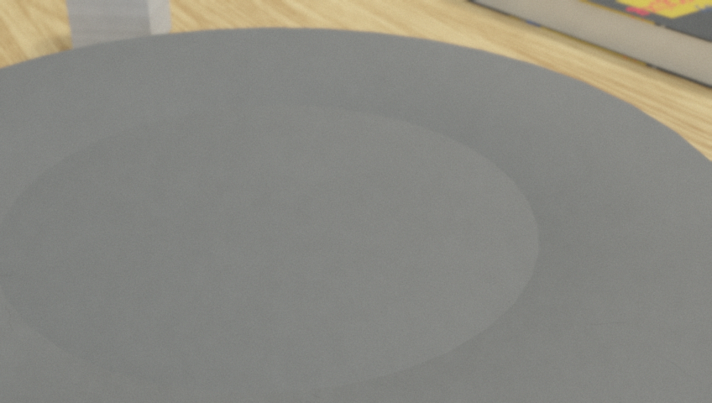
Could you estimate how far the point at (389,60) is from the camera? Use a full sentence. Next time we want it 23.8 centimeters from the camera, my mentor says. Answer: The point at (389,60) is at a depth of 32 centimeters.
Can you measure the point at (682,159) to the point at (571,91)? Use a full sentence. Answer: Between the point at (682,159) and the point at (571,91), the distance is 5.6 centimeters.
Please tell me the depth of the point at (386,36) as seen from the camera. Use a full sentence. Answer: In camera coordinates, the point at (386,36) has a depth of 33.6 centimeters.
